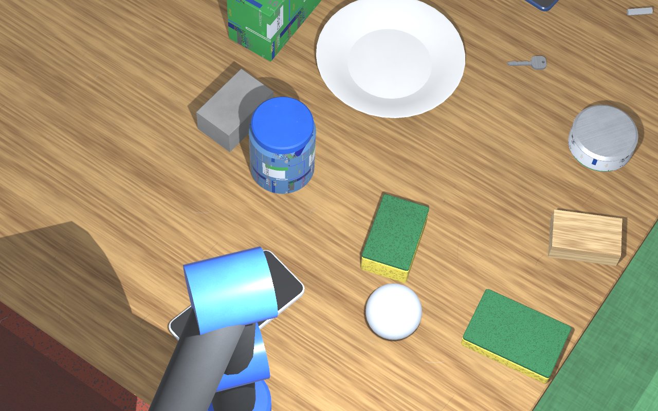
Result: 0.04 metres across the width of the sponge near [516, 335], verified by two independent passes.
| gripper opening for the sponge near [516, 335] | 0.04 metres |
